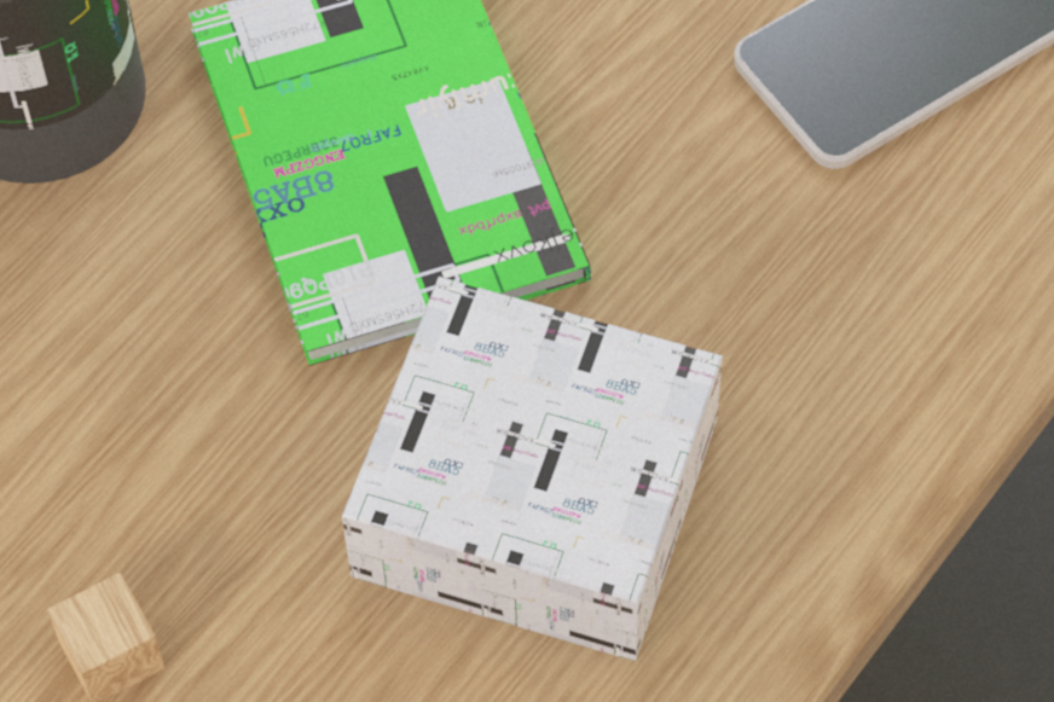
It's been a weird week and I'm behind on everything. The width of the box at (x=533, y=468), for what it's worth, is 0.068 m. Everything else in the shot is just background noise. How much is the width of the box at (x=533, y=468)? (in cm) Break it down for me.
Physical size ≈ 6.8 cm (given)
So the width is 6.8 cm.
